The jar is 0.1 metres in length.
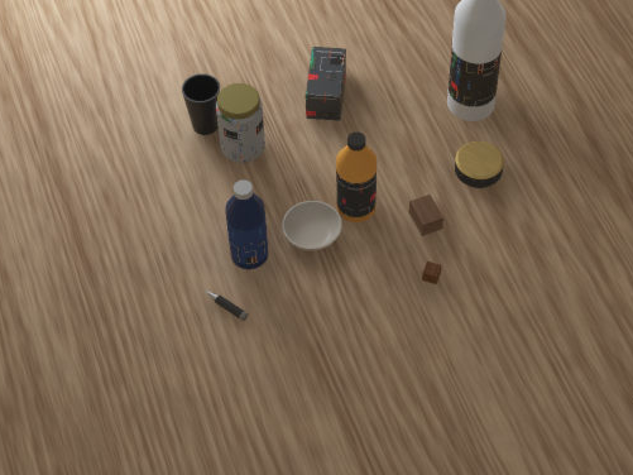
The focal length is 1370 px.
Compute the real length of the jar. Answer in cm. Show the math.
True span: about 10.0 cm, as given
So the length is 10.0 cm.
